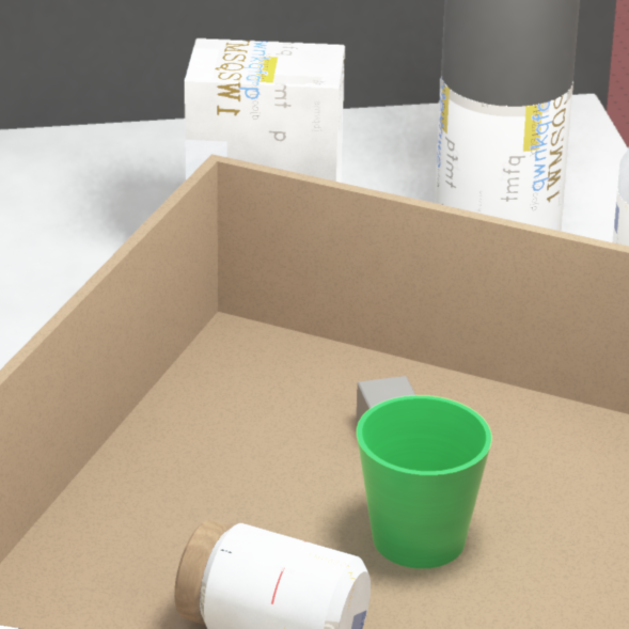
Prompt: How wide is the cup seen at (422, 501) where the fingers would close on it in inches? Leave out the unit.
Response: 3

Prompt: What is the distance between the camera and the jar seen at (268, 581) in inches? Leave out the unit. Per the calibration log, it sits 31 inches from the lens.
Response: 31

